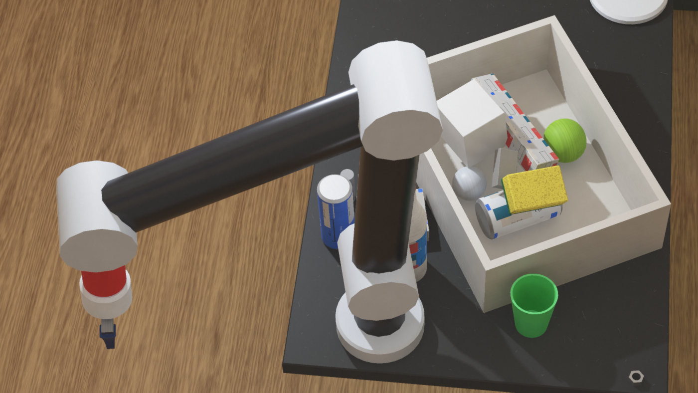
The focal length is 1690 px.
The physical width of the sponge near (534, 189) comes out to 0.06 m.
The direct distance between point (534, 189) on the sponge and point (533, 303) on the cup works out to 0.17 m.
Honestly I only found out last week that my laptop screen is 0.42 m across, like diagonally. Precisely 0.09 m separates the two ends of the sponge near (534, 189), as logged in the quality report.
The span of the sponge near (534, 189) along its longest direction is 0.09 m.
